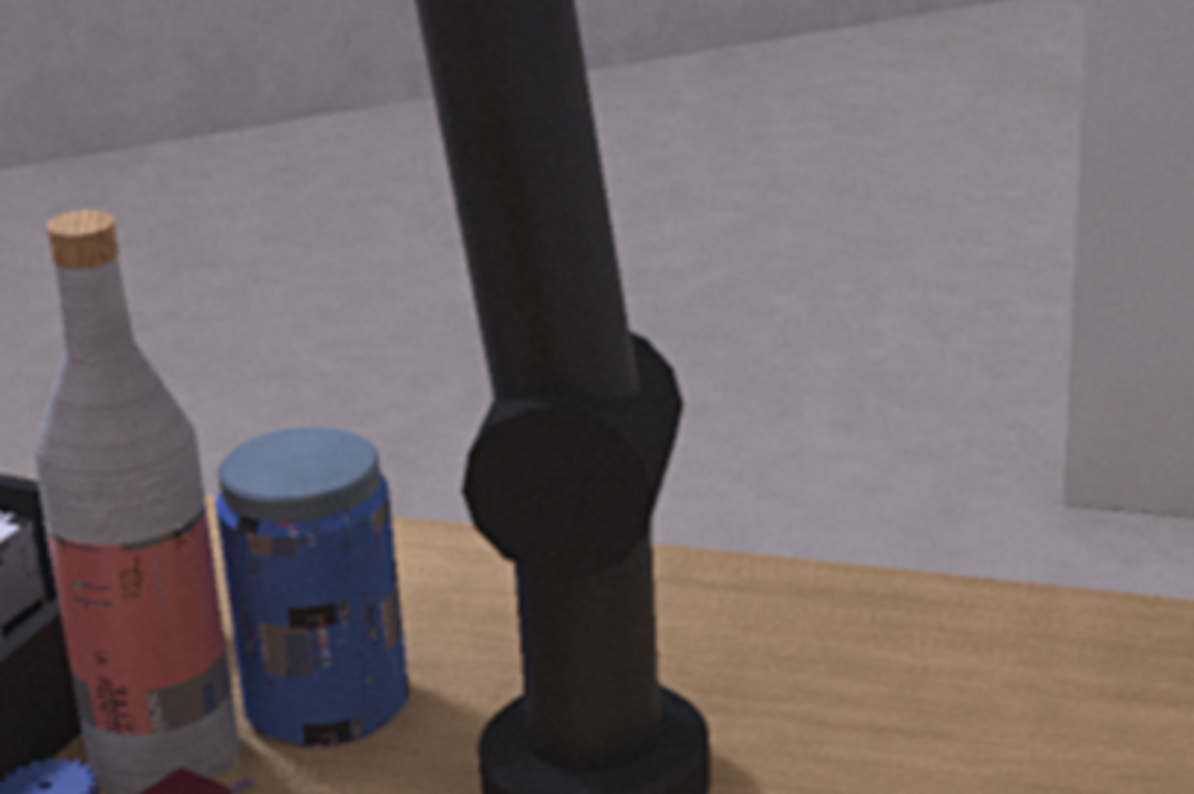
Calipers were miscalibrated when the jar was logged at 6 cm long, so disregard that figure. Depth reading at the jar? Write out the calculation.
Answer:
True span: about 16.5 cm
Edge pixels: (295, 431), (327, 744)
Apparent span = sqrt((327 - 295)^2 + (744 - 431)^2) = 315 px
Focal length: about 2420 px
Distance = focal length * true span / apparent span = 2420 * 16.5 / 315 = 126.8 cm
